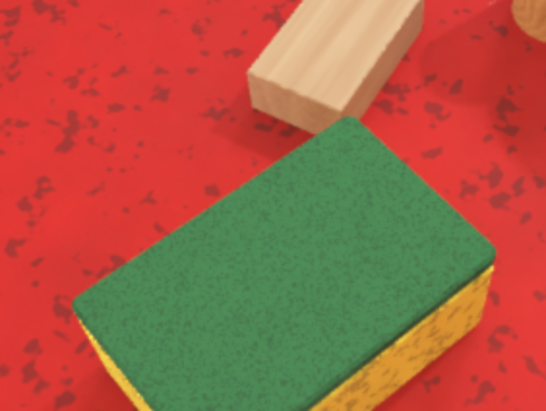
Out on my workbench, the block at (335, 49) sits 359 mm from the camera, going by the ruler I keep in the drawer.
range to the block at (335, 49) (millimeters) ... 359
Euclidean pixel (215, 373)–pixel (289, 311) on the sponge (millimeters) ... 27
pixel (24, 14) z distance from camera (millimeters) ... 409
